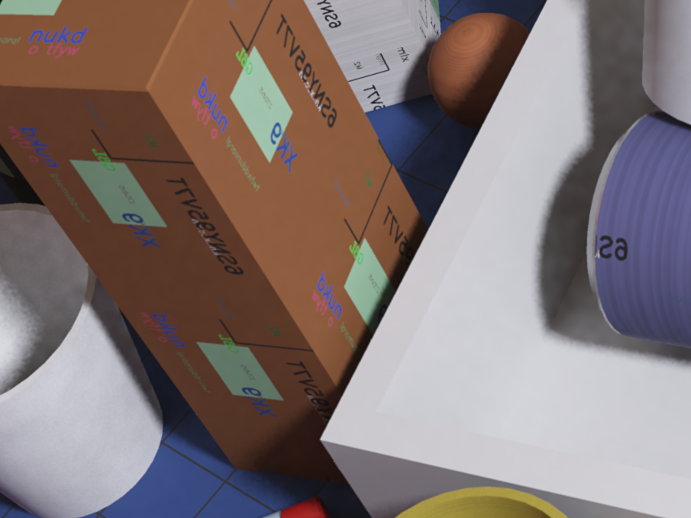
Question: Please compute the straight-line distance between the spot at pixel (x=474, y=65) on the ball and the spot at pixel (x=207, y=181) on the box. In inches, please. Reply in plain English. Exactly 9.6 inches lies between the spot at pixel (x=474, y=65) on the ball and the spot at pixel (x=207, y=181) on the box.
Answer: The vector from the spot at pixel (x=474, y=65) on the ball to the spot at pixel (x=207, y=181) on the box has a length of 9.6 inches.

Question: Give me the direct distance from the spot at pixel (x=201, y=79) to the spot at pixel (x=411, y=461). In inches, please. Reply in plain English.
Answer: The segment joining the spot at pixel (x=201, y=79) and the spot at pixel (x=411, y=461) has a length of 6.3 inches.

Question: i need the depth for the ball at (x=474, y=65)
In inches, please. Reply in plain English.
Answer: The range from the camera to the ball at (x=474, y=65) is 40.3 inches.

